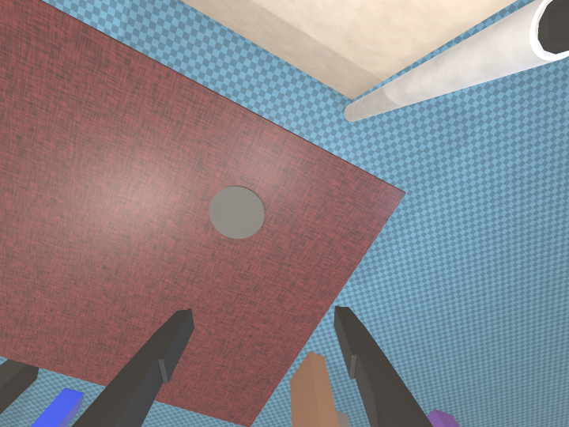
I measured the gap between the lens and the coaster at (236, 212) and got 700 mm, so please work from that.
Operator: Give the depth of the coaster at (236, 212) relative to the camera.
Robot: 700 mm.
